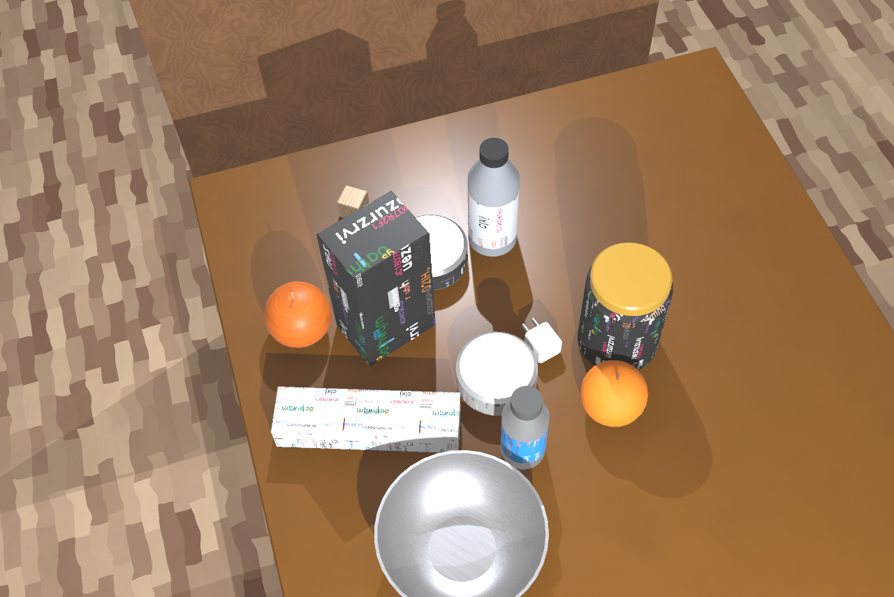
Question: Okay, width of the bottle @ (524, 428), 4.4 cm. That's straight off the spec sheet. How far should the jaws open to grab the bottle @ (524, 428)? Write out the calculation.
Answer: Real span = 4.4 cm (your figure)
So the width is 4.4 cm.
